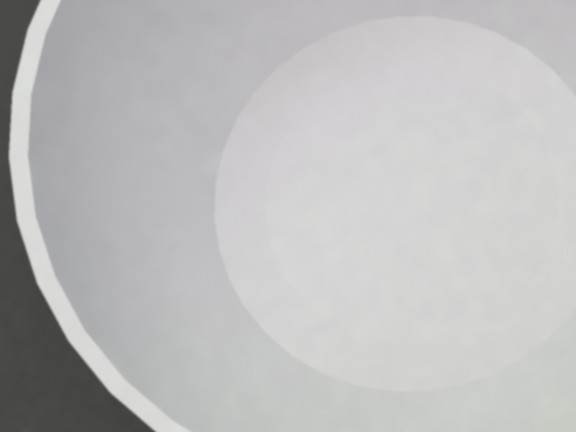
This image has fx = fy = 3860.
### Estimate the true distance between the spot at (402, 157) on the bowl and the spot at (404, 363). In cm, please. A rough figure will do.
4 cm

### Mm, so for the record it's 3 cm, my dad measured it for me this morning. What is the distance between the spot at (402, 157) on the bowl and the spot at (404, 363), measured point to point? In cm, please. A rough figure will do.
3 cm

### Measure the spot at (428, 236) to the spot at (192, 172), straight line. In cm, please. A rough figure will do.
3 cm

